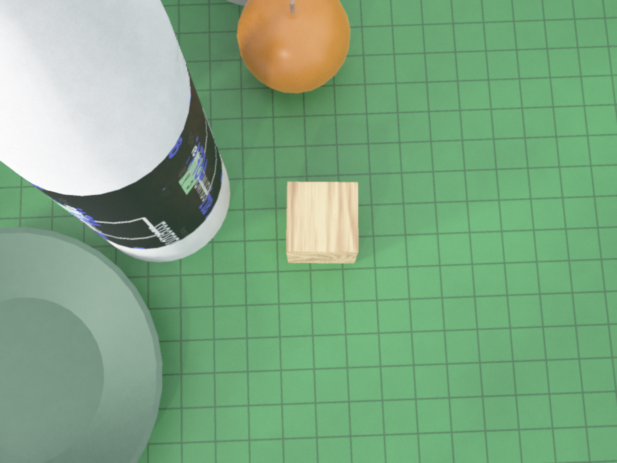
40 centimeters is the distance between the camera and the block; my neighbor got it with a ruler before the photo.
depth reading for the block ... 40 centimeters
